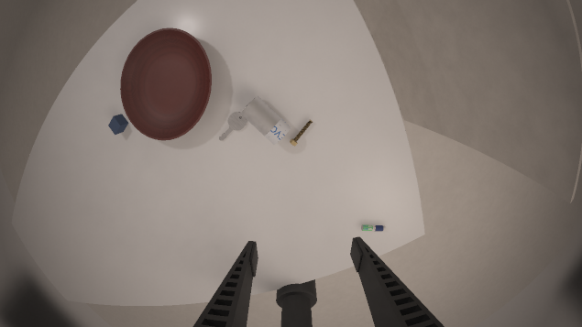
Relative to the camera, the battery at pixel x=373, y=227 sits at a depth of 35.1cm.
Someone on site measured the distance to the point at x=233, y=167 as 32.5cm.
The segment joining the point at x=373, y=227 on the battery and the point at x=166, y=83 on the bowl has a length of 41cm.
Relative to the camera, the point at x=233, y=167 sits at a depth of 32.5cm.
